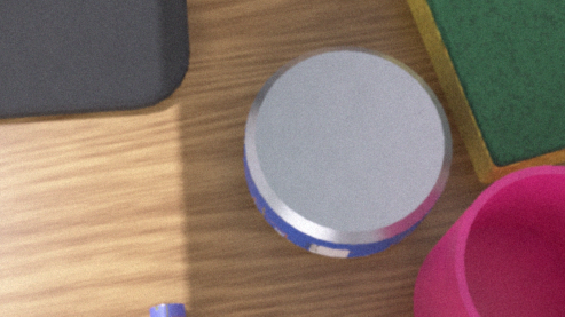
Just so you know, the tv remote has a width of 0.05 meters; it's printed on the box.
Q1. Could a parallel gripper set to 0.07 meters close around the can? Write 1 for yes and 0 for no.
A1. 0

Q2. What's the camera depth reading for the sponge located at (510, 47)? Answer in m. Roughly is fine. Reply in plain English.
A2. The z-distance from the camera to the sponge located at (510, 47) is 0.43 meters.

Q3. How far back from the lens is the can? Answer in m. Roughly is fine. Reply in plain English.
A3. The can sits 0.41 meters from the camera.

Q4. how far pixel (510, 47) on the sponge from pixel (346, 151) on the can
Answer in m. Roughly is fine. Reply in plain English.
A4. A string stretched from pixel (510, 47) on the sponge to pixel (346, 151) on the can would measure 0.09 meters.

